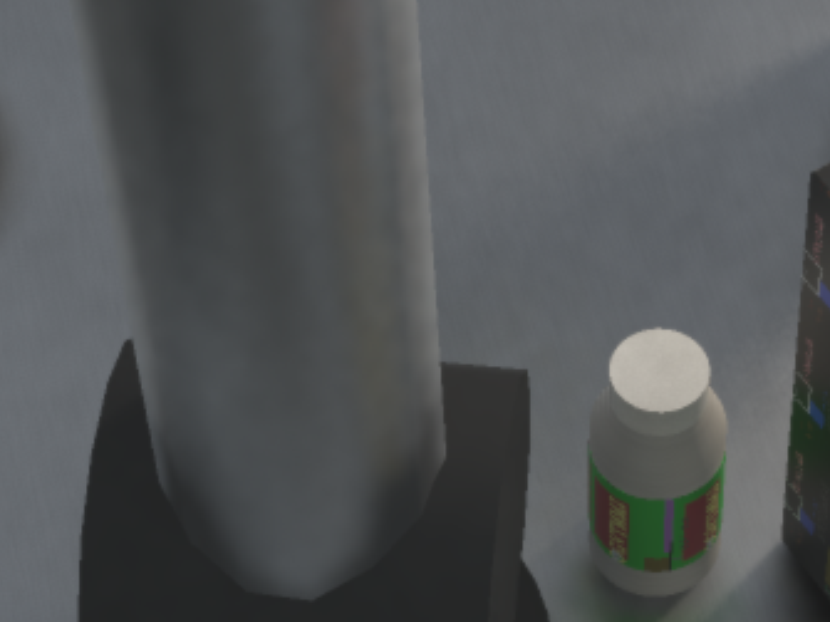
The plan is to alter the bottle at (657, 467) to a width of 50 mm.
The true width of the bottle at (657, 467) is 41 mm.
